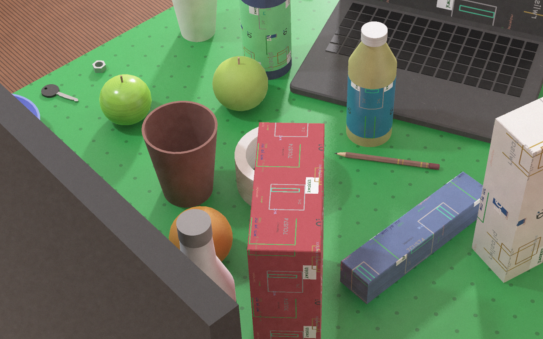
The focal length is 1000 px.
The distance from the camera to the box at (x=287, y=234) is 873 millimetres.
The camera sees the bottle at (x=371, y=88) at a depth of 1168 millimetres.
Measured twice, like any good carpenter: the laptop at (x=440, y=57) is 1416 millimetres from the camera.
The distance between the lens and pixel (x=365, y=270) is 1129 millimetres.
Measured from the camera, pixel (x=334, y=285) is 1166 millimetres away.
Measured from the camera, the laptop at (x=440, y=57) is 1416 millimetres away.
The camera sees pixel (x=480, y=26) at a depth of 1457 millimetres.
